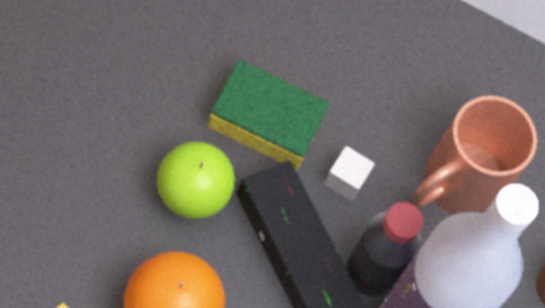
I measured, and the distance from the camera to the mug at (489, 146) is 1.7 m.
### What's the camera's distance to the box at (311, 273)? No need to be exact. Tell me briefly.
That's 1.6 m.

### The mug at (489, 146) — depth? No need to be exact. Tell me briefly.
It's 1.7 m away.

